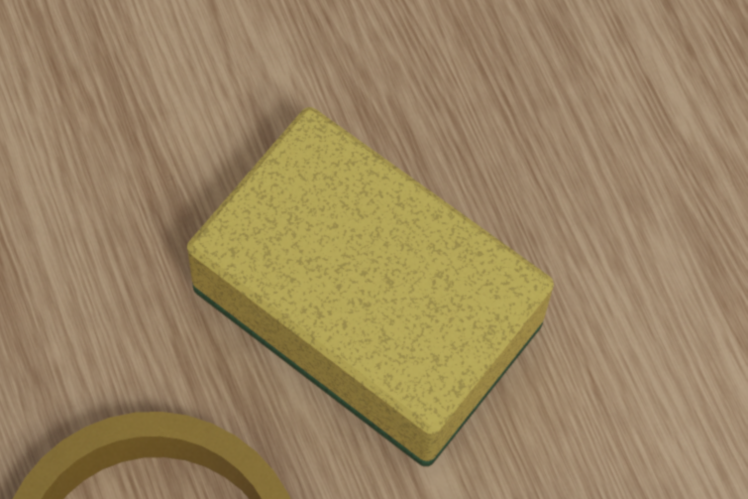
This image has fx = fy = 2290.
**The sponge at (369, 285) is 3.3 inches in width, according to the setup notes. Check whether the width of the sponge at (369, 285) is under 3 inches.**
No

